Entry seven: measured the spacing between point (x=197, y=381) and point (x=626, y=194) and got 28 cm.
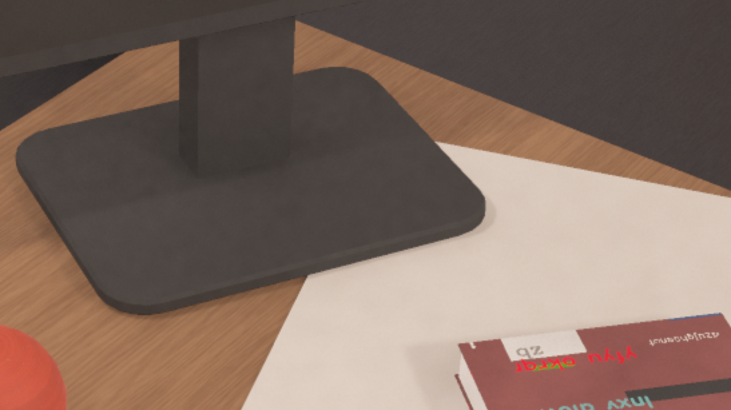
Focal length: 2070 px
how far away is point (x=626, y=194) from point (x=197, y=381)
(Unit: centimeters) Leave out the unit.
28

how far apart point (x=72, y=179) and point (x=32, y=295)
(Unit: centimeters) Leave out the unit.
8.9

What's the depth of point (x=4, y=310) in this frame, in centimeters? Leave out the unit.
102.1

